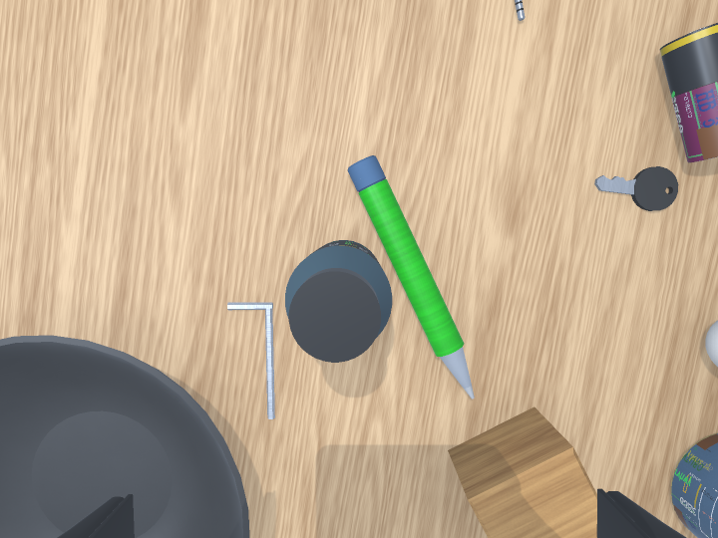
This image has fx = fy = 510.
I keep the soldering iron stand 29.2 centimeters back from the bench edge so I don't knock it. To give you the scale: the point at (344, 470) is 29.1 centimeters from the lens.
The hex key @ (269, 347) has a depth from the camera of 28.1 centimeters.
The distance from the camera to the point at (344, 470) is 29.1 centimeters.
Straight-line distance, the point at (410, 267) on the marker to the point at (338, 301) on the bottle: 10.5 centimeters.
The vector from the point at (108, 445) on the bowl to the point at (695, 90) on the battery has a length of 35.7 centimeters.
